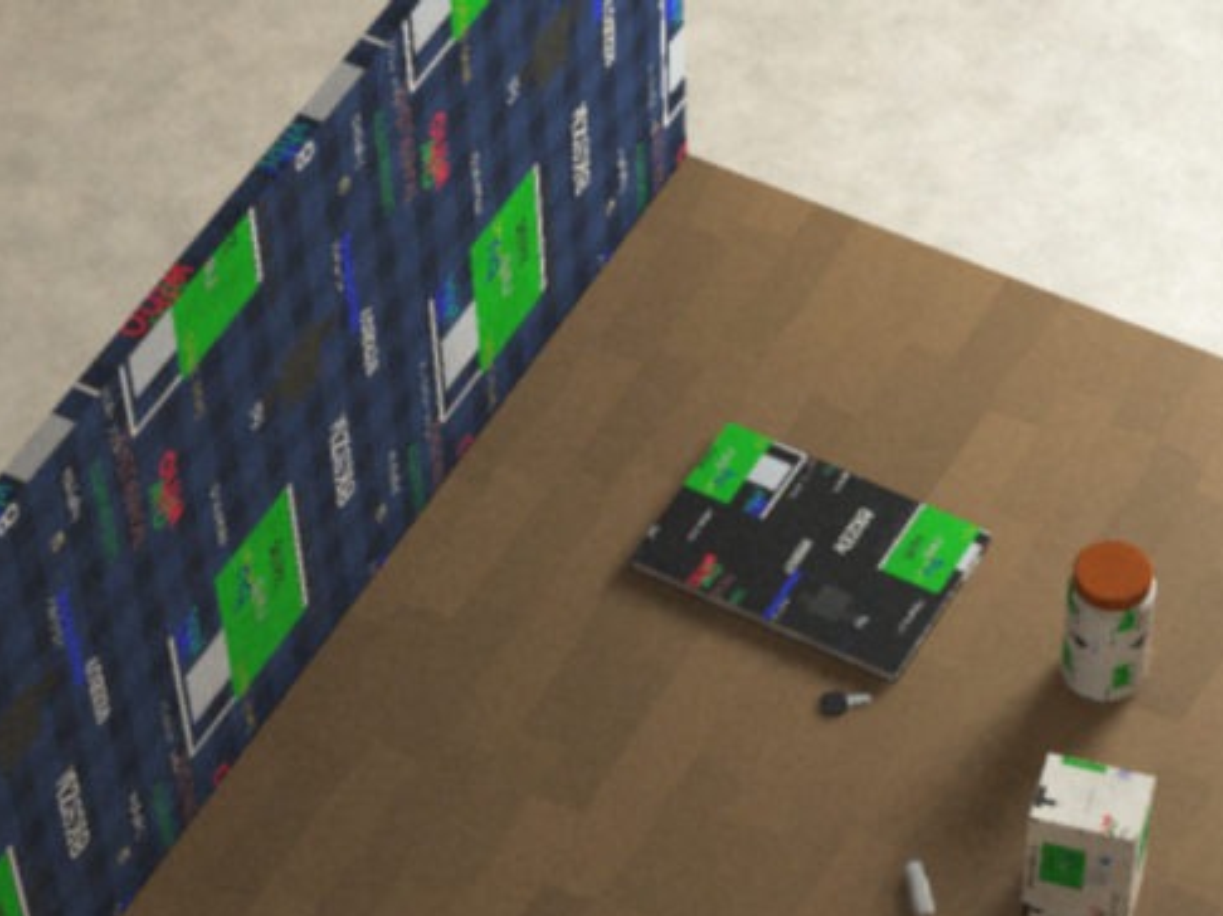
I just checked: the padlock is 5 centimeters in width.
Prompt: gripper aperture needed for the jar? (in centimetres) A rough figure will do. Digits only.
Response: 6

